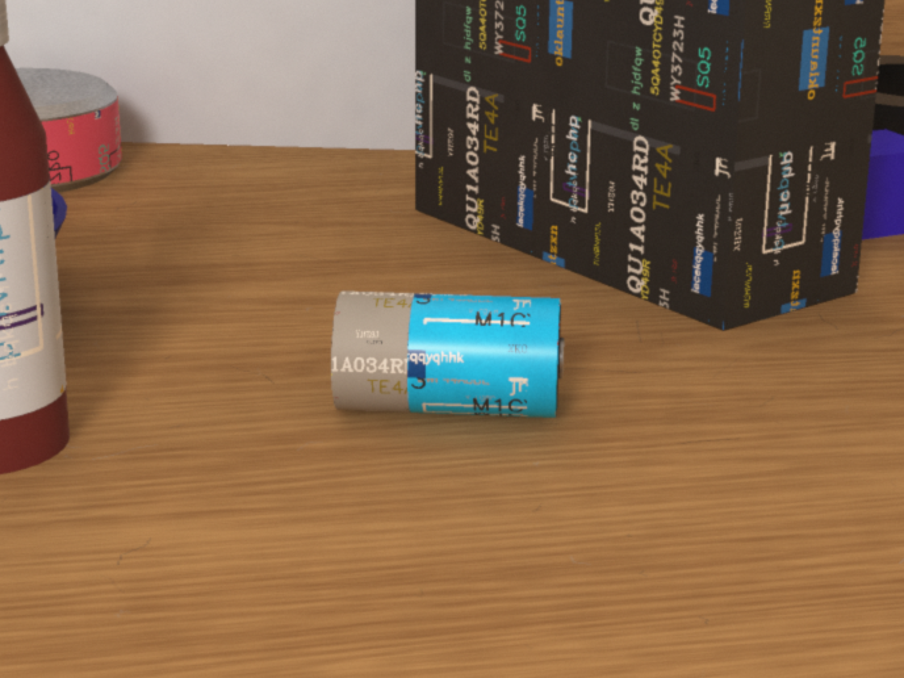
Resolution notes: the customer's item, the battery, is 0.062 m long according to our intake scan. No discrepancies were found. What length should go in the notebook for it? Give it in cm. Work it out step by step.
Real span = 6.2 cm, as given
Answer: 6.2 cm
